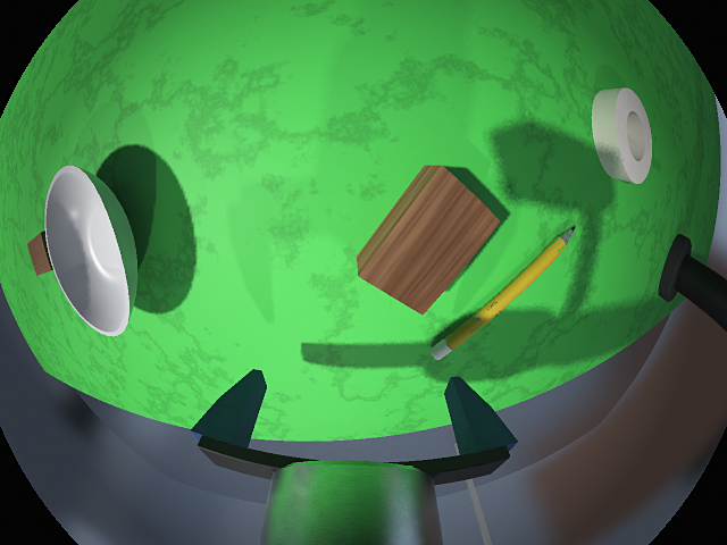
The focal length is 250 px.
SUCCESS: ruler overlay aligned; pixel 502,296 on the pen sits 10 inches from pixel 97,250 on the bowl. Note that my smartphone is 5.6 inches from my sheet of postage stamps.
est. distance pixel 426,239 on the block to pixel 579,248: 5 inches
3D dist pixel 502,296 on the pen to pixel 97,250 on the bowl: 10 inches
